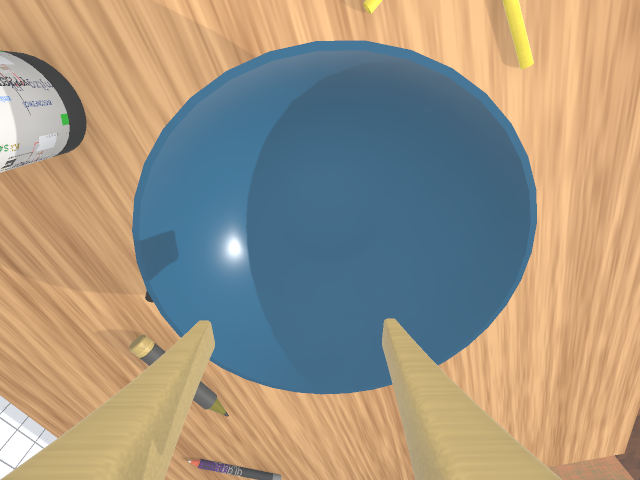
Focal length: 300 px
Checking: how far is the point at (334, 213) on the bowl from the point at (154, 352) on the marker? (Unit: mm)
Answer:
About 205 millimeters.
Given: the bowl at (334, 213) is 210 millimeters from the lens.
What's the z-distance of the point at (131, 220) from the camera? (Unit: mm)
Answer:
About 212 millimeters.
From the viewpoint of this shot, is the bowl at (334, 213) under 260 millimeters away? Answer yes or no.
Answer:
Yes.
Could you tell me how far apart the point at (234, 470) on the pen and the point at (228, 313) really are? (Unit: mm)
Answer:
About 294 millimeters.
